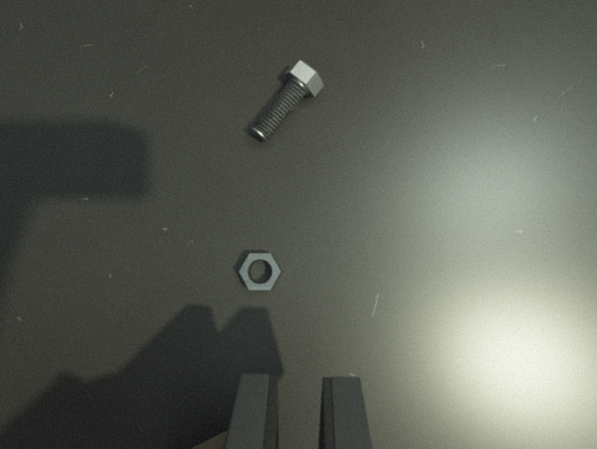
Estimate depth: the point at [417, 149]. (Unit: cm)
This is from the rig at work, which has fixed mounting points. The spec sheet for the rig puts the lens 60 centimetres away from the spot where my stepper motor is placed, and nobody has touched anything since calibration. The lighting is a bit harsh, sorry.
About 16 cm.
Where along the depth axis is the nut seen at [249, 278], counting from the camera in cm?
About 15.2 cm.
